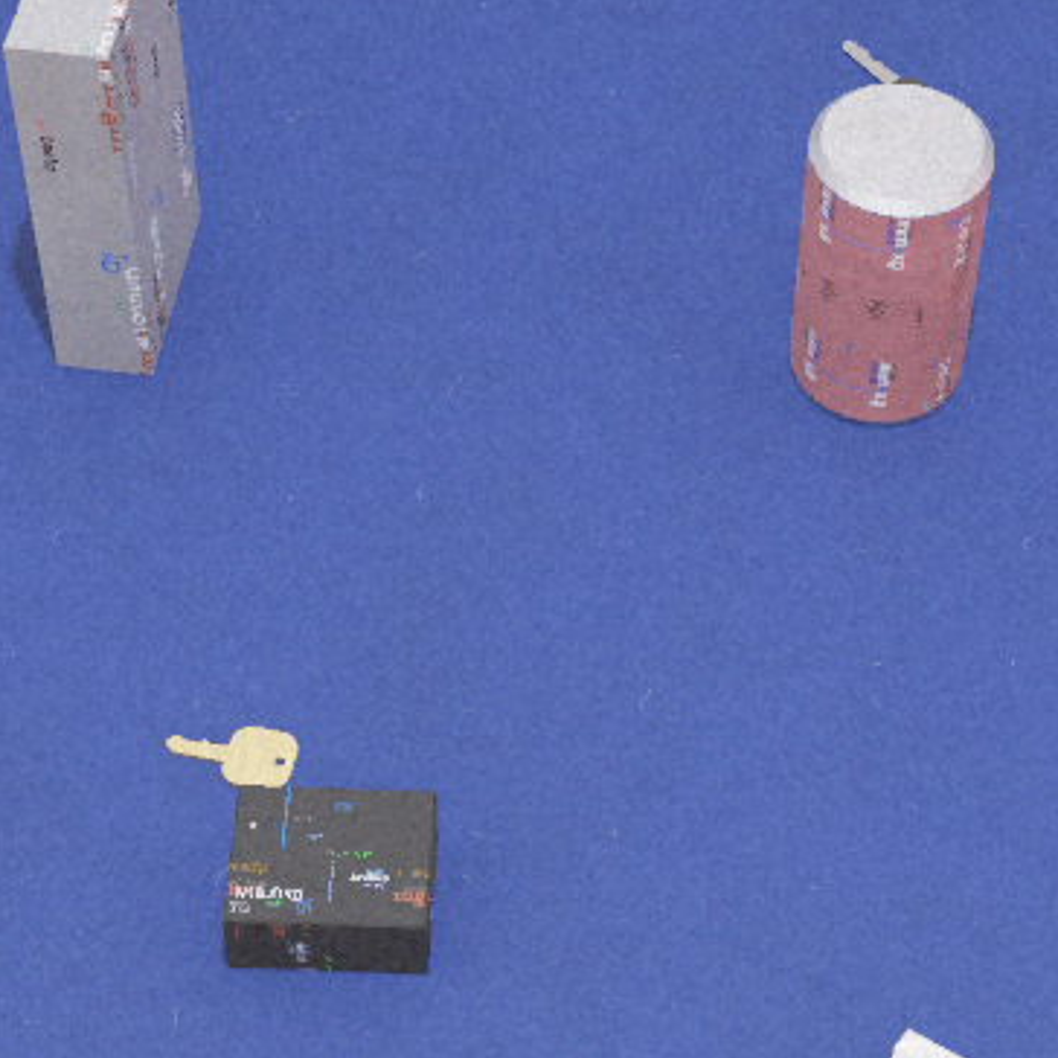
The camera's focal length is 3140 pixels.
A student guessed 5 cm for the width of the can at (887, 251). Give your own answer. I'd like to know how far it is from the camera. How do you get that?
Real size: about 6.3 cm
Edges: (800, 243), (977, 263)
Apparent size = sqrt((977 - 800)^2 + (263 - 243)^2) = 178 px
Distance = focal length * real size / apparent size = 3140 * 6.3 / 178 = 111.1 cm
